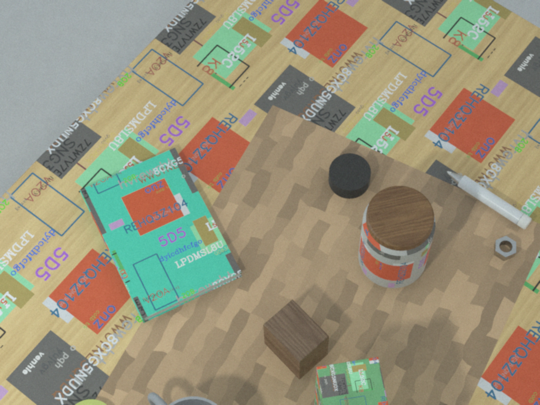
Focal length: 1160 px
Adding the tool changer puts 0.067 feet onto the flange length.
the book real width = 0.4 feet
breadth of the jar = 0.3 feet
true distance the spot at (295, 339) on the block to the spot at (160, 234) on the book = 0.8 feet
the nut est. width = 0.1 feet
